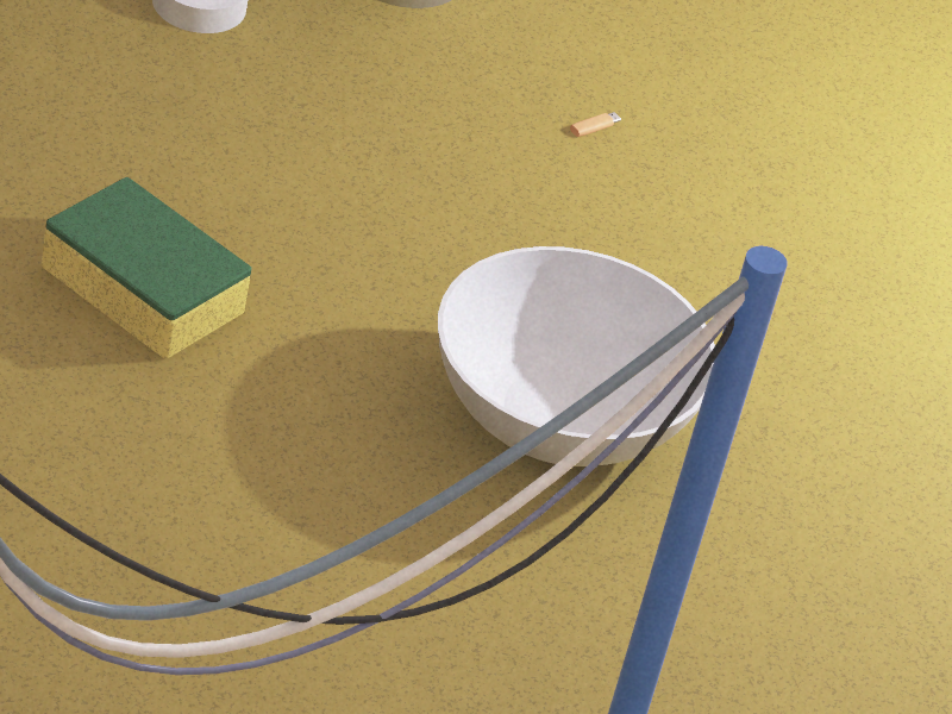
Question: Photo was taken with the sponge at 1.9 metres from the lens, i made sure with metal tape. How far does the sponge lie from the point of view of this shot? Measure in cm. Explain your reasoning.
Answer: Depth ≈ 190.0 cm (from the question)
So the depth is 190.0 cm.
